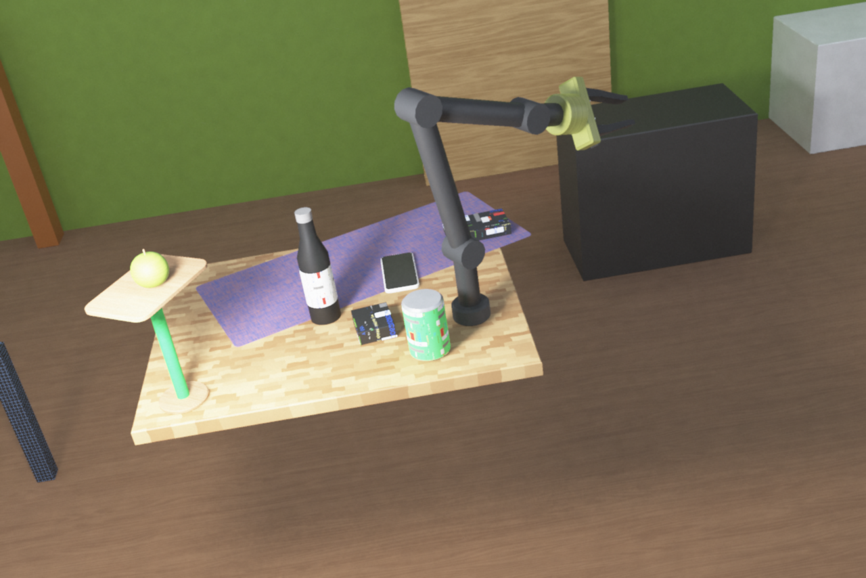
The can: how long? Approx. 0.4 ft.
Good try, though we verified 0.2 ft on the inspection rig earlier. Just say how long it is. 0.2 ft.
